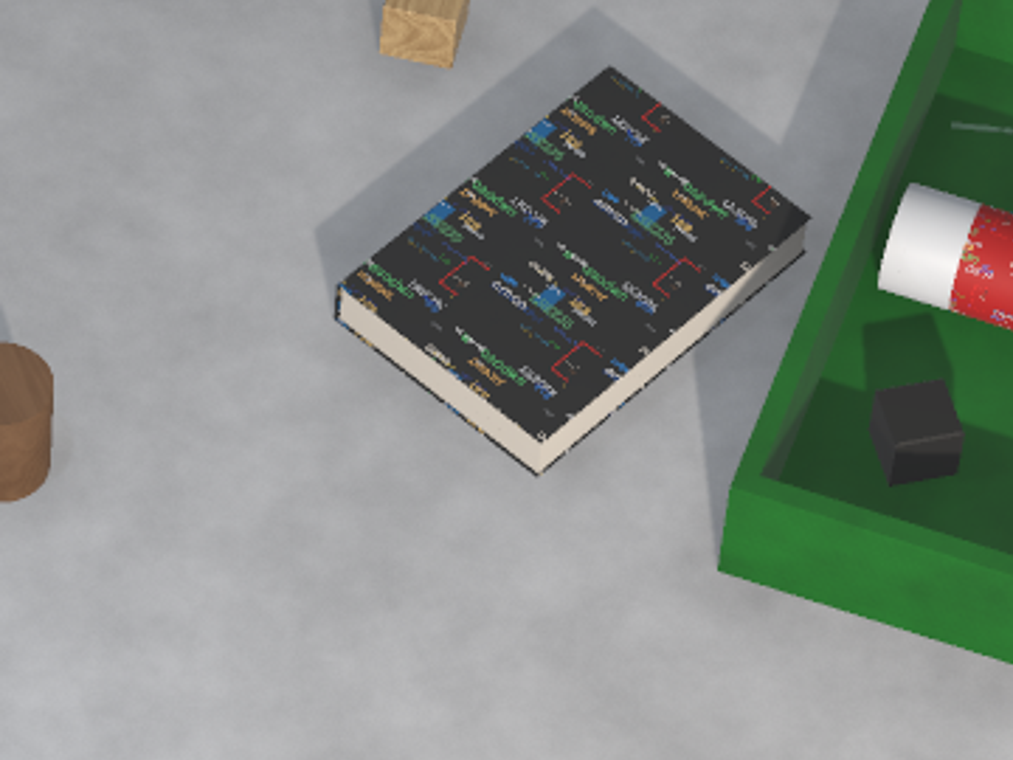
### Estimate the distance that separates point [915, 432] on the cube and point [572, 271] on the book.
0.21m

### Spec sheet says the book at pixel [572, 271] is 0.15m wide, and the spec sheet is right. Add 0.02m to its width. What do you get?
0.17m

